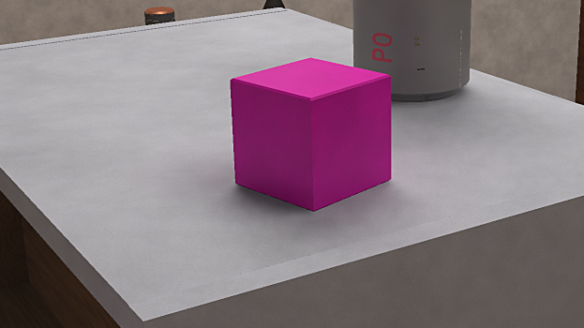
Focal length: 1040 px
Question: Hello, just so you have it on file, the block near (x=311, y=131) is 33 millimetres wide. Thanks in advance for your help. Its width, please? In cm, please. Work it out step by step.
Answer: True size = 3.3 cm (given)
So the width is 3.3 cm.
